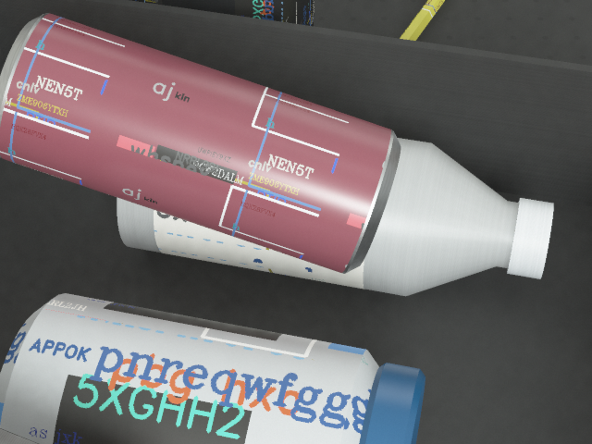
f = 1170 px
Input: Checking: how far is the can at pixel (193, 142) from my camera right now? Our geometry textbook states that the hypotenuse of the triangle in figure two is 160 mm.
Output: Its depth is about 382 mm.
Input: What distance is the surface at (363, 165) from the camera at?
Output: 386 mm or so.
